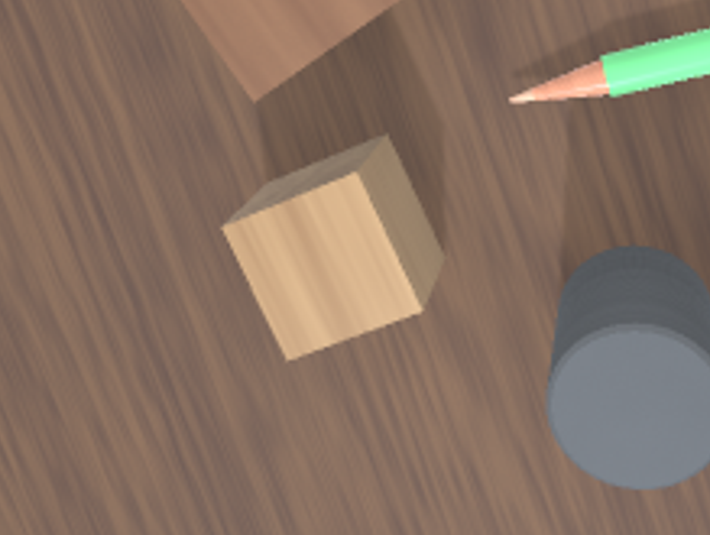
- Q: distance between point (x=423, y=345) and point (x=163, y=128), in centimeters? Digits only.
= 9.8
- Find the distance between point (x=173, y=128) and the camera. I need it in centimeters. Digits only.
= 34.1
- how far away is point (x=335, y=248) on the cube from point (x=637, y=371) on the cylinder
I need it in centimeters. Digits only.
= 8
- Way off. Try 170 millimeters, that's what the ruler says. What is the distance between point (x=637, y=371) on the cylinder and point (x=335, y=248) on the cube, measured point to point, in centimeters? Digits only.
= 17
